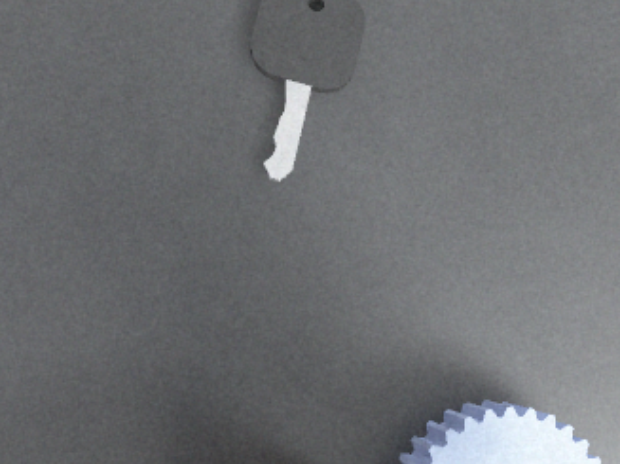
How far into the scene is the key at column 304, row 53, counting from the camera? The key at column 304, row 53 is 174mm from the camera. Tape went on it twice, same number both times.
174mm.
